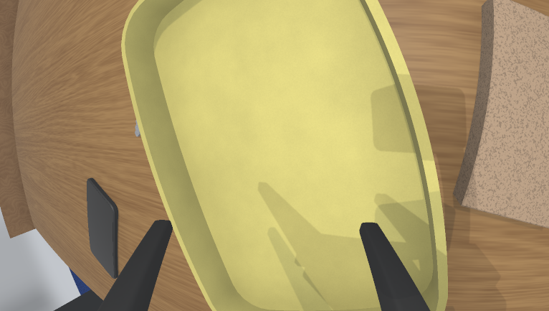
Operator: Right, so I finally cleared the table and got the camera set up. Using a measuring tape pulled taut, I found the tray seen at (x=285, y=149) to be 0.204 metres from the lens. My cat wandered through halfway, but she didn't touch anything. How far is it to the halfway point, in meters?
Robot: 0.102 metres.
